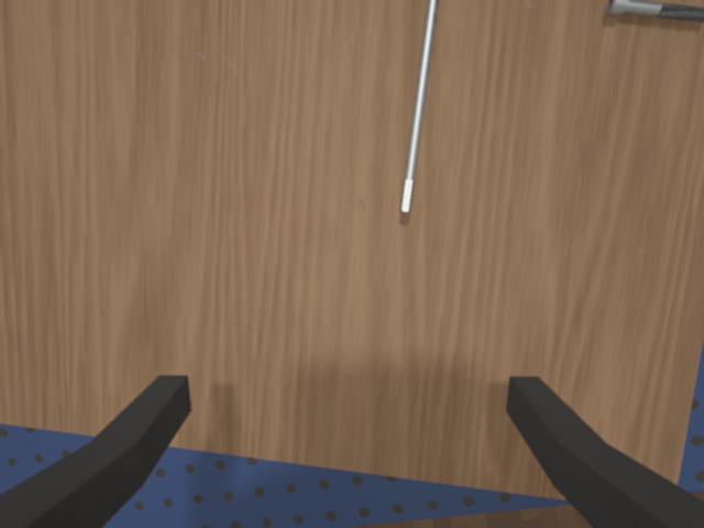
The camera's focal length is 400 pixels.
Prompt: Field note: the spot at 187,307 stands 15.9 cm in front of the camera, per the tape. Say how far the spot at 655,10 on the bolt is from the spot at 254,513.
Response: Approximately 22.9 cm

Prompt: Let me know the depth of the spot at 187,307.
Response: 15.9 cm

